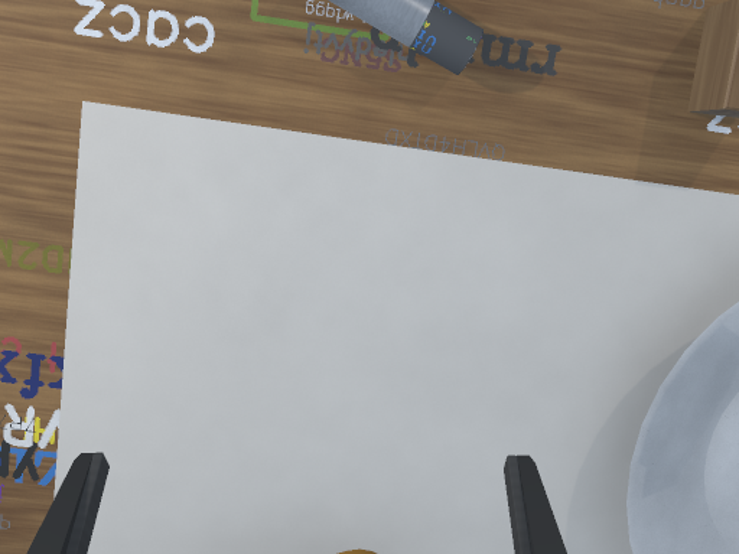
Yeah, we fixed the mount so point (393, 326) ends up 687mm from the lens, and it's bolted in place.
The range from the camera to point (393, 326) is 687mm.
